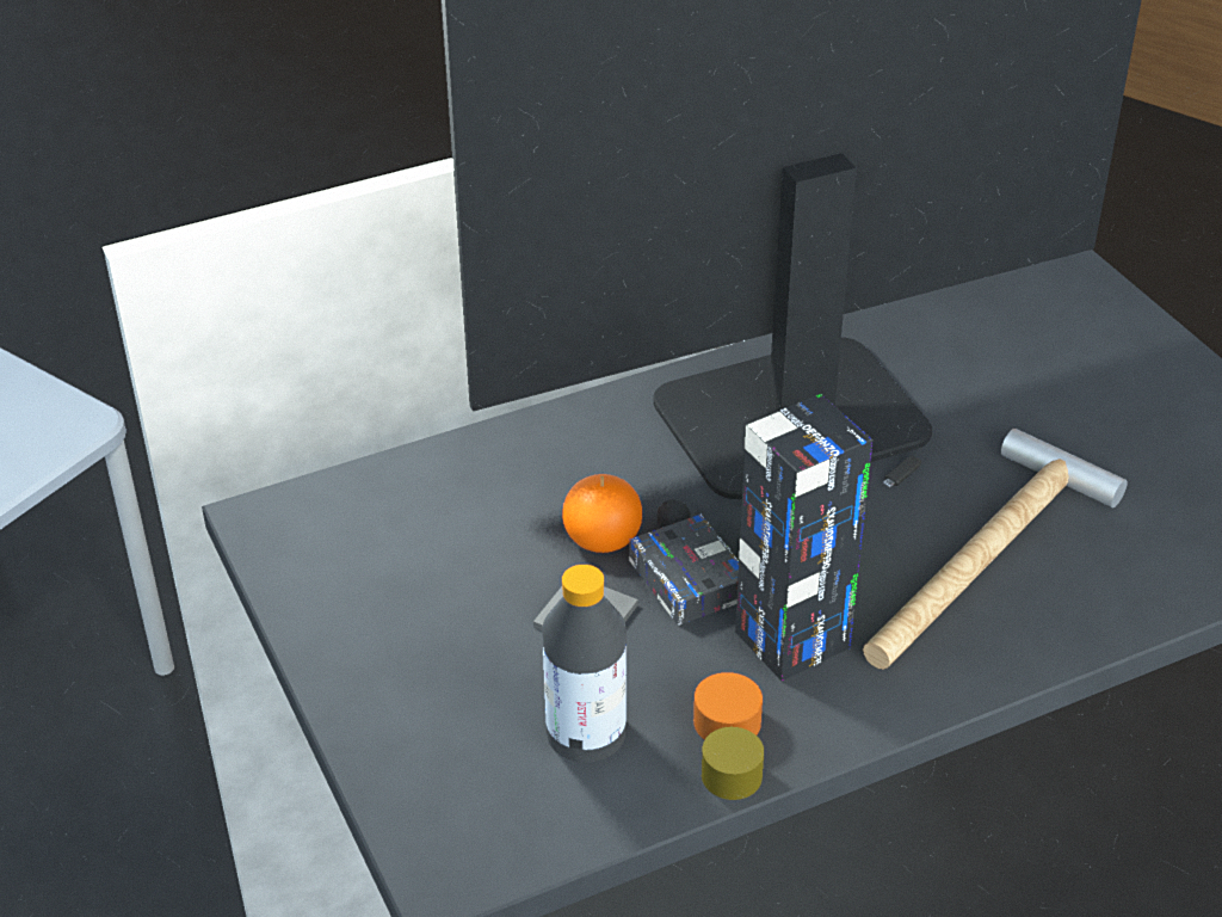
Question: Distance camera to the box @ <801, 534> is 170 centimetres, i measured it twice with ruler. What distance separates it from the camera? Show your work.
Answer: Distance from the camera ≈ 170.0 cm (as stated)
Answer: 170.0 cm
